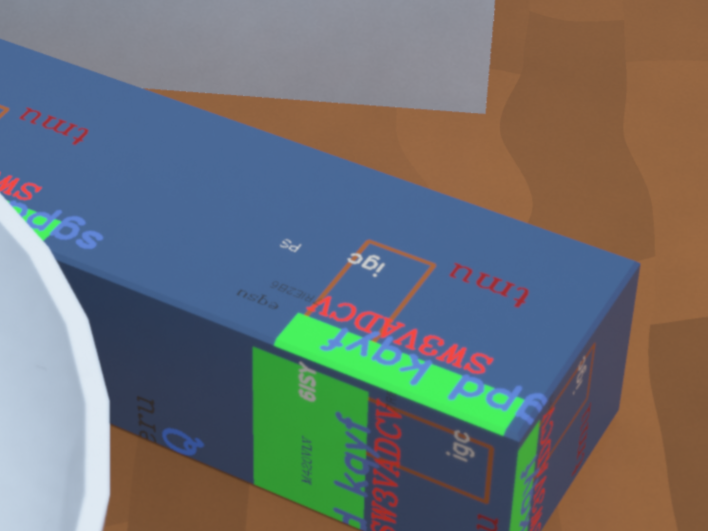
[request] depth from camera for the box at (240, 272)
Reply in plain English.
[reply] Relative to the camera, the box at (240, 272) sits at a depth of 14.1 inches.
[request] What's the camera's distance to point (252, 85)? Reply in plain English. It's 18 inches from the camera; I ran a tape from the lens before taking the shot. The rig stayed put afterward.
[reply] The depth of point (252, 85) is 18 inches.
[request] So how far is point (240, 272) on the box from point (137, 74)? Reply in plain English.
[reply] From point (240, 272) on the box to point (137, 74) it is 4.4 inches.
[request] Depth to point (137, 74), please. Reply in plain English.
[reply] The camera is separated from point (137, 74) by 18 inches.
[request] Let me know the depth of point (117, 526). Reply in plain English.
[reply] In camera coordinates, point (117, 526) has a depth of 14.3 inches.
